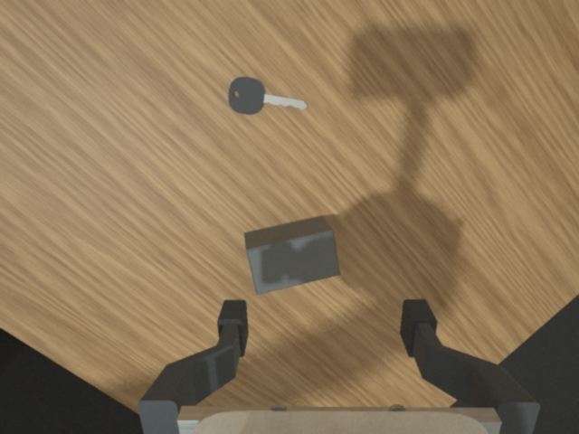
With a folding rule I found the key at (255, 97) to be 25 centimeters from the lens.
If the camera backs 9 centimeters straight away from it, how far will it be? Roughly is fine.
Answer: 34 centimeters
